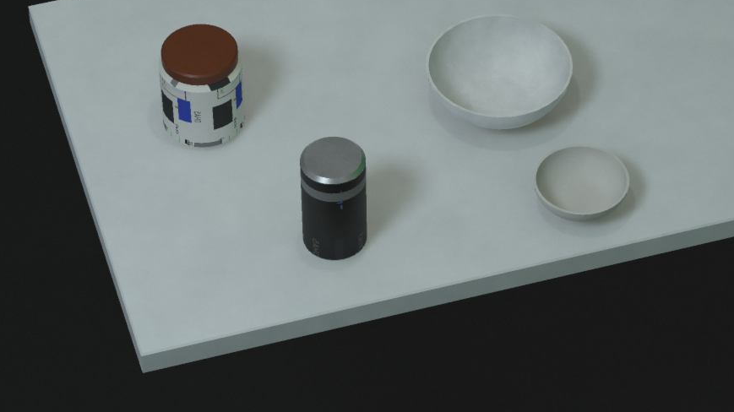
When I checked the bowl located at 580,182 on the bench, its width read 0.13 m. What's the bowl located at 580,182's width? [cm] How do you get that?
Actual size ≈ 13.0 cm (given)
No estimate is needed, so the answer is 13.0 cm.
